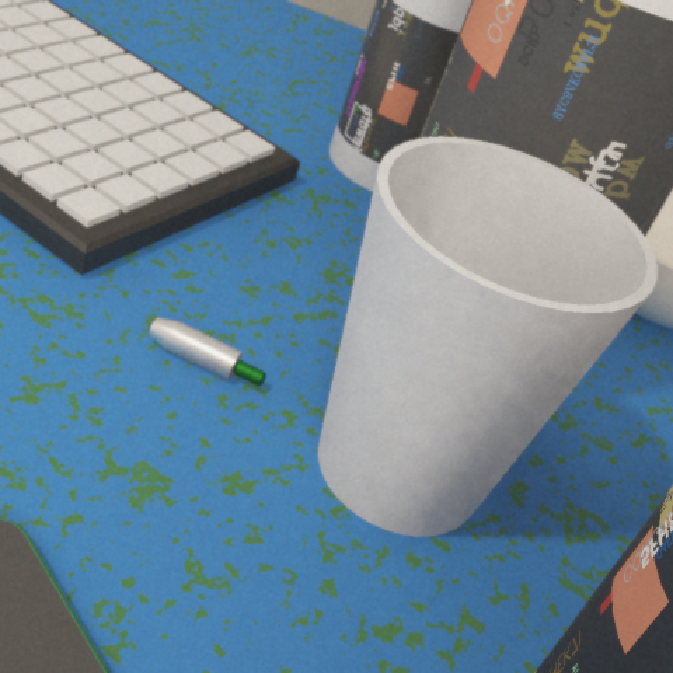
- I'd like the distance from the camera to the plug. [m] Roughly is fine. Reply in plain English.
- The plug sits about 0.33 m away.
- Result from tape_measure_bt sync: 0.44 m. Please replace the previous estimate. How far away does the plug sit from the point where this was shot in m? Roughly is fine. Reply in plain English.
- That's 0.44 m.
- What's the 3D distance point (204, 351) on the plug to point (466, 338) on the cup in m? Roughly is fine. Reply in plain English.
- I get 0.15 m.
